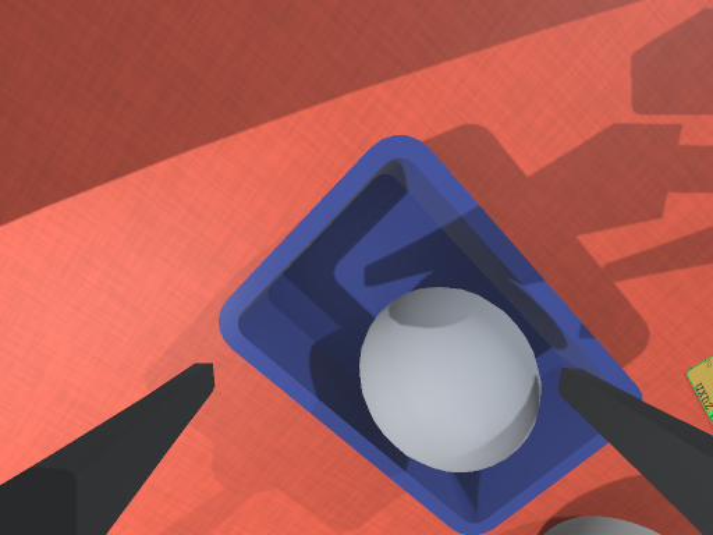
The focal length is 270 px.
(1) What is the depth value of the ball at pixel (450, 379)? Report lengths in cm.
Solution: about 7.7 cm
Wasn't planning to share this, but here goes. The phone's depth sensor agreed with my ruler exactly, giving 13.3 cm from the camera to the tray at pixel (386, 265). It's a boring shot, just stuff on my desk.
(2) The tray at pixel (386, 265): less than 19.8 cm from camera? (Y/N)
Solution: Y
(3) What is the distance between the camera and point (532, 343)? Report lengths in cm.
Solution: about 14.4 cm
